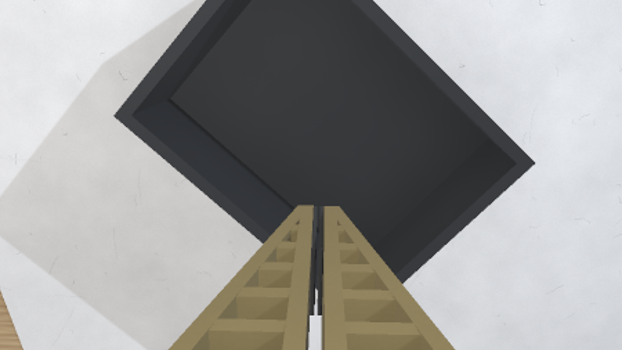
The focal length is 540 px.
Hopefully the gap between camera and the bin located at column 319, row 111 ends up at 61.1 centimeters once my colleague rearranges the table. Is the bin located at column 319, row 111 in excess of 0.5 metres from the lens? No
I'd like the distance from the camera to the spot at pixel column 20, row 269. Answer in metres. Depth: 0.365 metres.
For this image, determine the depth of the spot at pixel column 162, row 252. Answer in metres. Depth: 0.354 metres.
